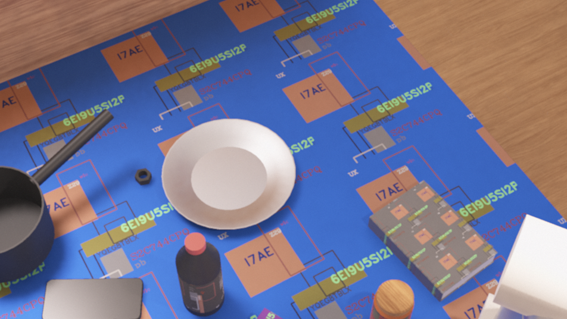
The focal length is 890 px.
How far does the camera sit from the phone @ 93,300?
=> 1.4 m.
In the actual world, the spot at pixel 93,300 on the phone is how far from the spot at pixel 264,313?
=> 0.3 m.
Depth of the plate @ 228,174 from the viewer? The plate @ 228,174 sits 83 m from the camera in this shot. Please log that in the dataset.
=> 83 m can't be right. It looks like about 1.6 m.
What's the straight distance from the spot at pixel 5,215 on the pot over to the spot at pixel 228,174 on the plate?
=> 0.4 m.
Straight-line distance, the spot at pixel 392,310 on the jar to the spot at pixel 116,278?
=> 0.5 m.
